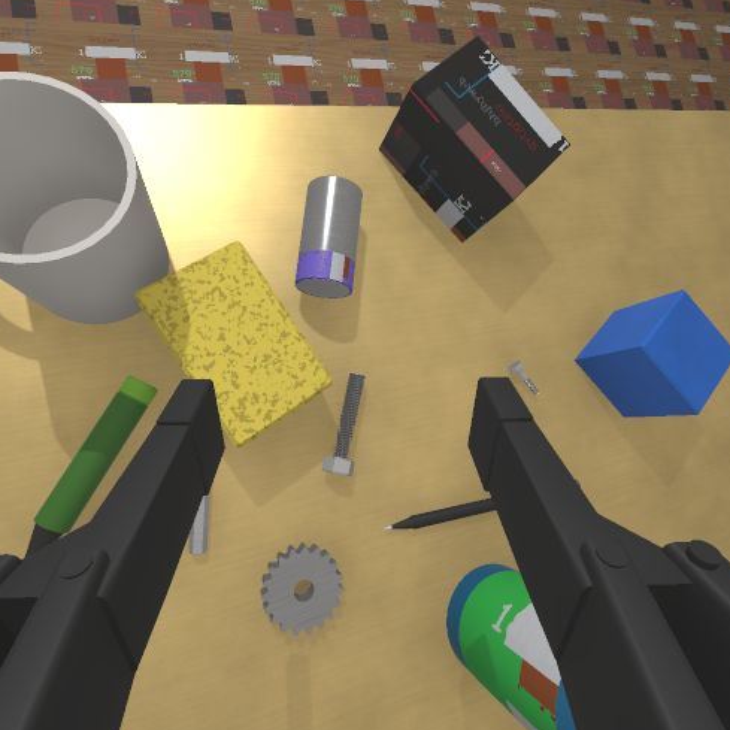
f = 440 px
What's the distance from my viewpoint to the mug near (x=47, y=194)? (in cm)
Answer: 21.4
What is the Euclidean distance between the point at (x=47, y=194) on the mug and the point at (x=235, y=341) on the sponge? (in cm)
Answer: 12.1
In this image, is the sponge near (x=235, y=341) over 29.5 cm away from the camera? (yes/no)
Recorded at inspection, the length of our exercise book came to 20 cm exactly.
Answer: no
